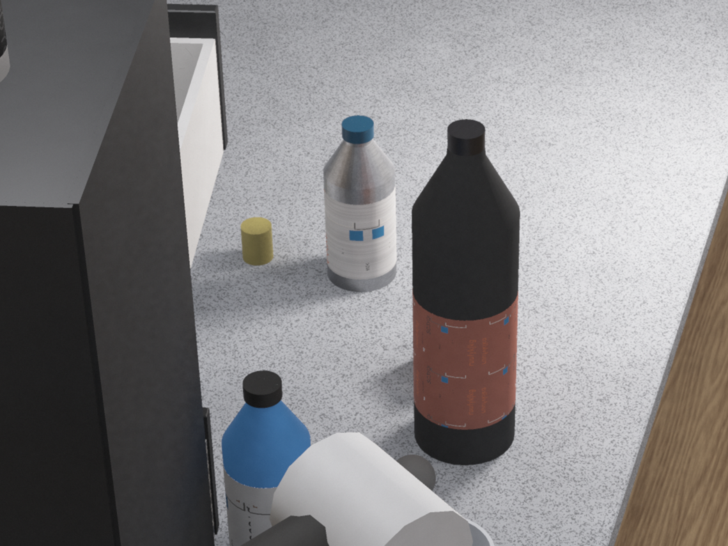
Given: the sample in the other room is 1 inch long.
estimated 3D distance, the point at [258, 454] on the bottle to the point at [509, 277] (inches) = 10.3
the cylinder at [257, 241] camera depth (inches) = 79.4
